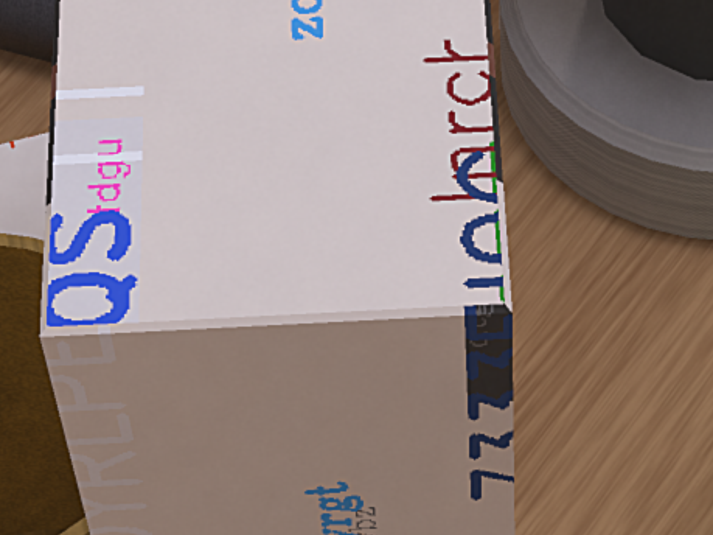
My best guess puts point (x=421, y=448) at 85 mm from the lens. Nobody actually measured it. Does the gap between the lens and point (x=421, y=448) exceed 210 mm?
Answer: yep
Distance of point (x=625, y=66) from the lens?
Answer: 685 mm
